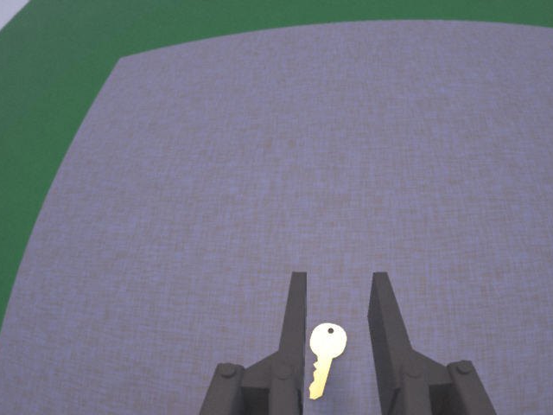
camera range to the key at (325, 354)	19cm
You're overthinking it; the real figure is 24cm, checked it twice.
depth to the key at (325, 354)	24cm
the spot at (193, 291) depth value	29cm
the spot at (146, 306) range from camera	29cm
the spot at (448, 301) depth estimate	24cm
